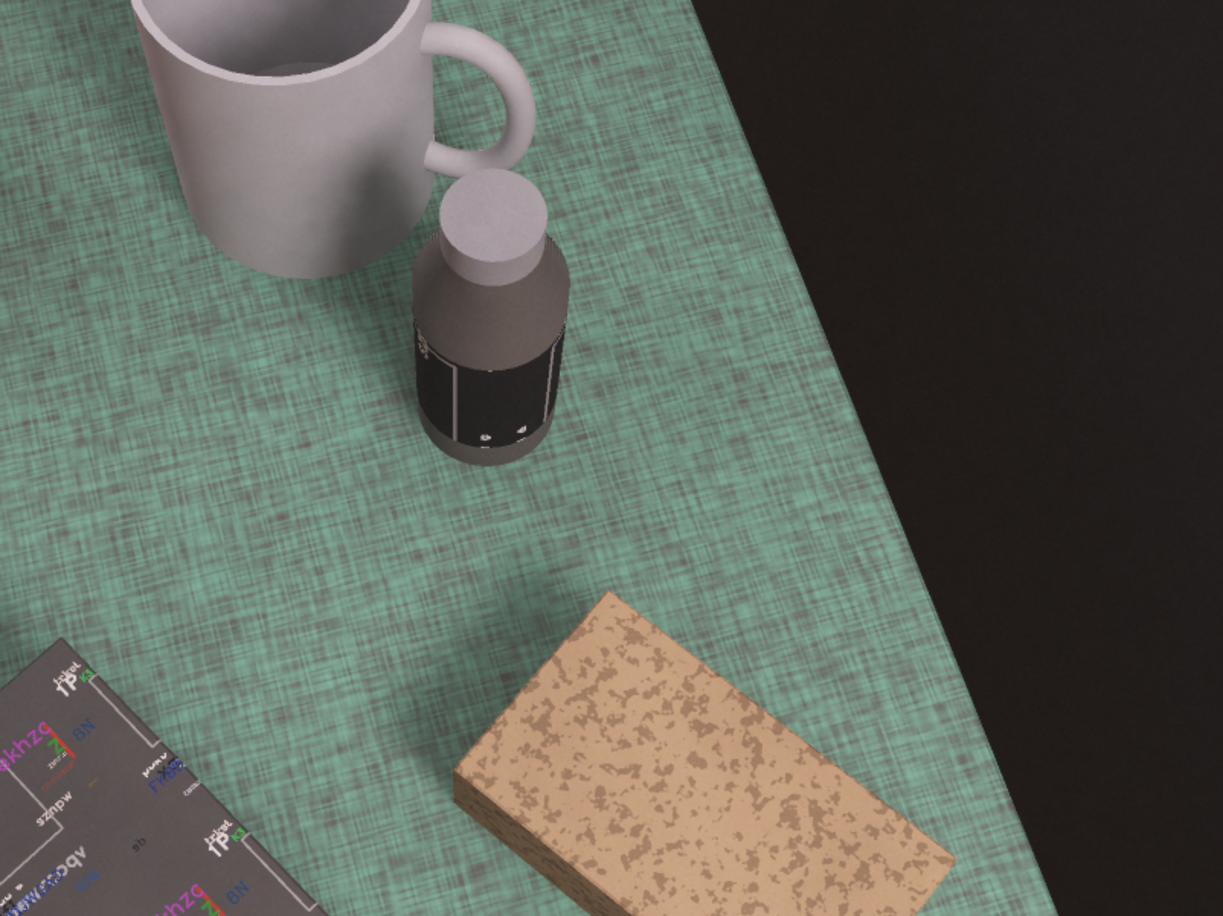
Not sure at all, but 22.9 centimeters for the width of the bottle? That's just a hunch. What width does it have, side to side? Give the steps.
Distance ≈ 48.8 cm
Edges: (414, 317), (566, 317)
Apparent span = 566 - 414 = 152 px
Focal length ≈ 1660 px
True span = distance × apparent span / focal length = 48.8 × 152 / 1660 = 4.5 cm
